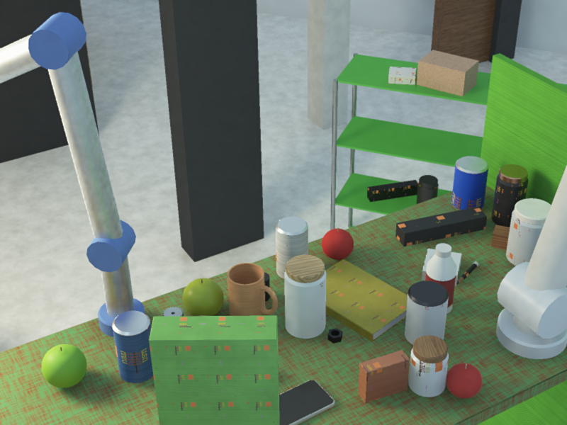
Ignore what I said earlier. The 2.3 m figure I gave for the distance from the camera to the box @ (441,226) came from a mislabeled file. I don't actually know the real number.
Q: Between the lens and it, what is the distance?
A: I'd estimate 1.99 m.
